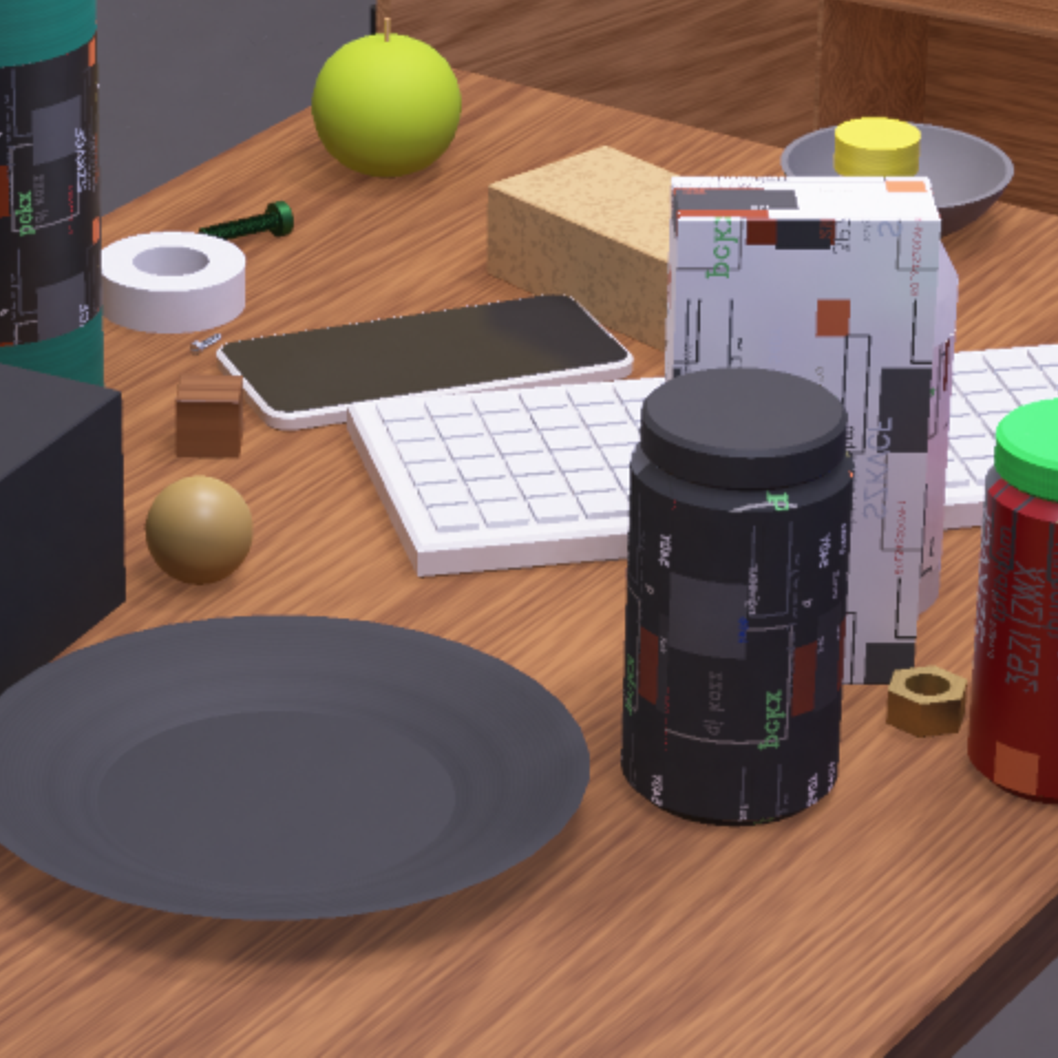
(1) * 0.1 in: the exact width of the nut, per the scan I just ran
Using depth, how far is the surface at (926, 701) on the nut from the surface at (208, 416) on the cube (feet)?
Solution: 1.1 ft
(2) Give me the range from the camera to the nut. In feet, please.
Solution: 5.7 ft
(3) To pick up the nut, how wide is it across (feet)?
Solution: I think there's been a mix-up: it looks like 0.1 ft, not 0.1 in.
